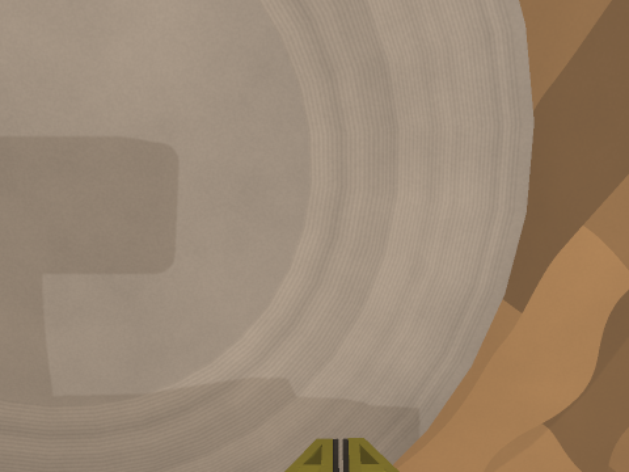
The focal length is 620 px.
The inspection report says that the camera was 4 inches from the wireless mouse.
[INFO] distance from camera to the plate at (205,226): 6.9 inches
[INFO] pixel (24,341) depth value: 7.4 inches
